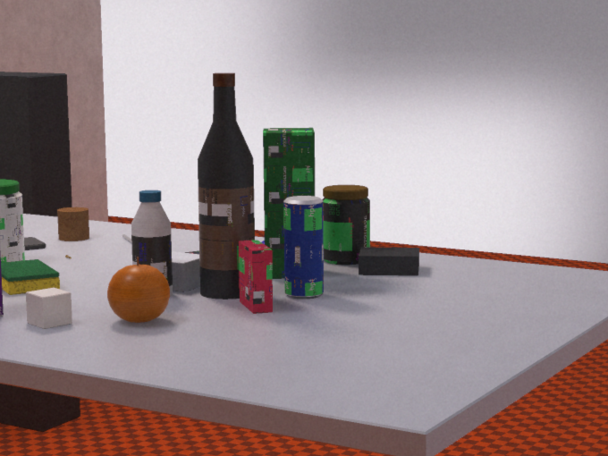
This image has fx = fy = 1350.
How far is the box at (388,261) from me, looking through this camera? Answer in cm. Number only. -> 197
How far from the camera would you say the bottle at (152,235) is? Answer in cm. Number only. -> 181
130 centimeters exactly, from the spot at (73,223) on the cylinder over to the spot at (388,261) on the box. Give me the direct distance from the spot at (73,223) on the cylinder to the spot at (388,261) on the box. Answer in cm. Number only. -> 130
